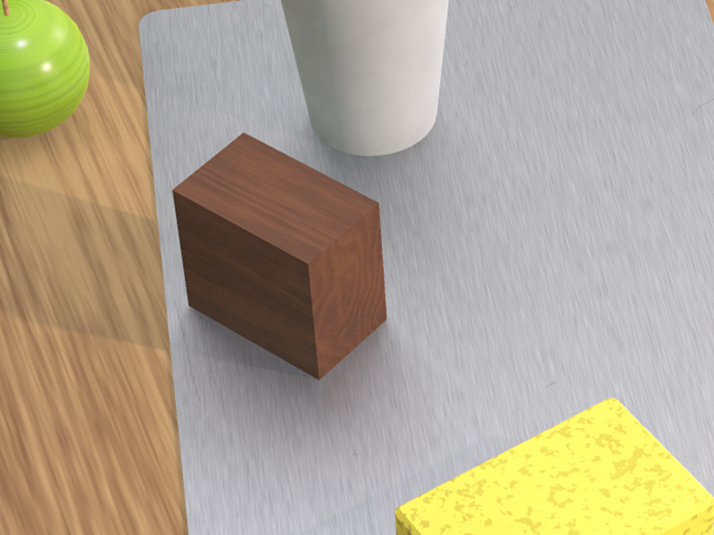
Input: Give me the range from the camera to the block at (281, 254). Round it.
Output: Approx. 1.05 m
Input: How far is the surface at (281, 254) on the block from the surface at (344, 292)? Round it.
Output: Approx. 0.04 m
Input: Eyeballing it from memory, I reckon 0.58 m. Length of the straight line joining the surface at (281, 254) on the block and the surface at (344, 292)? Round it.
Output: Approx. 0.04 m
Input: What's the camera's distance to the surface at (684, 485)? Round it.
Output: Approx. 0.99 m
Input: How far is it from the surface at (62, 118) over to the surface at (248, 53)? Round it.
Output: Approx. 0.1 m
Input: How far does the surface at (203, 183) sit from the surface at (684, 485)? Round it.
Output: Approx. 0.23 m
